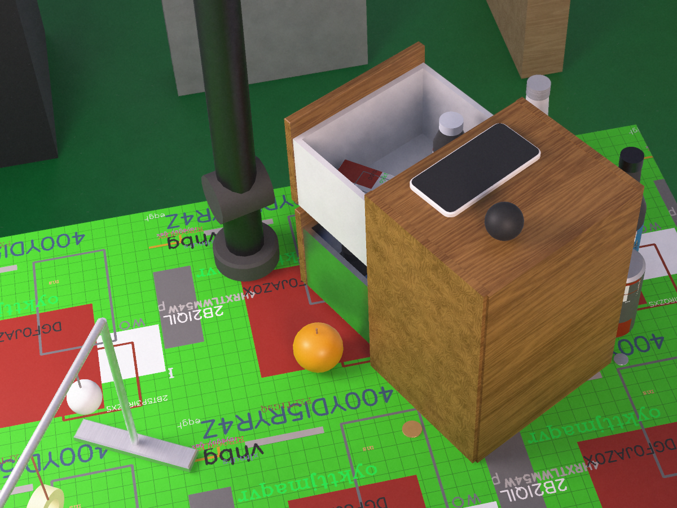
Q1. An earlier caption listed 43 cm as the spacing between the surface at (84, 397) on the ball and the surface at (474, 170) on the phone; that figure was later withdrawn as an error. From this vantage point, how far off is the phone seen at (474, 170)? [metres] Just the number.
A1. 1.57

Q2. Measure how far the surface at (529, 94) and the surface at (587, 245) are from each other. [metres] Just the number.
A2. 0.26

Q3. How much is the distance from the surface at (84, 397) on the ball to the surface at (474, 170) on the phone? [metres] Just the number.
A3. 0.51

